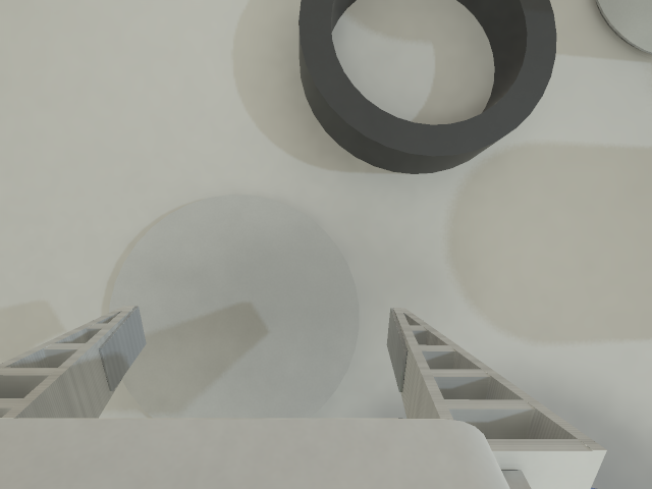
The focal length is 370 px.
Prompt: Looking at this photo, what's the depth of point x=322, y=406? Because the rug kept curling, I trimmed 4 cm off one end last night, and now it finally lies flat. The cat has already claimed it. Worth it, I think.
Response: 14.8 cm.

